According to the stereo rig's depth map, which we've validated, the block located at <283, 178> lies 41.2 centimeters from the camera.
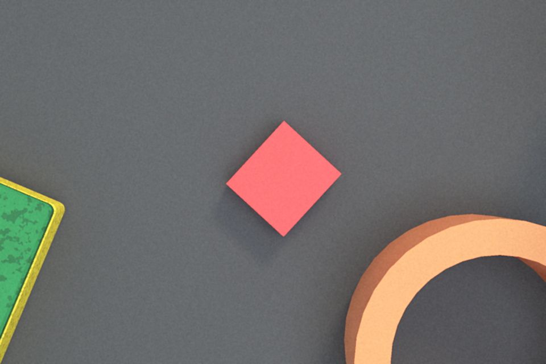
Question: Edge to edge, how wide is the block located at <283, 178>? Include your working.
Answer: Distance from the camera ≈ 41.2 cm (your figure)
Opposite edges: (254, 210), (312, 147)
Apparent span = sqrt((312 - 254)^2 + (210 - 147)^2) = 86 px
Focal length ≈ 960 px
Actual span = distance from the camera * apparent span / focal length = 41.2 * 86 / 960 = 3.7 cm
